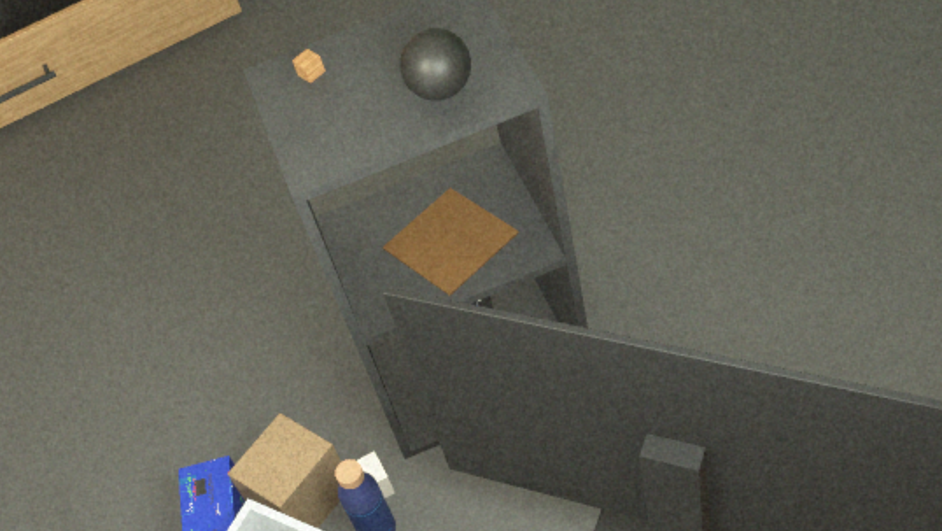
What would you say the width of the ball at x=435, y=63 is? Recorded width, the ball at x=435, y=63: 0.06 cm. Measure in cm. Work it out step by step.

0.06 cm can't be right, so I'll go by the picture.
Distance from the camera: about 115.9 cm
Edges: (400, 64), (470, 64)
Size in pixels = 470 - 400 = 70 px
Focal length: about 1260 px
True size = distance from the camera * size in pixels / focal length = 115.9 * 70 / 1260 = 6.4 cm
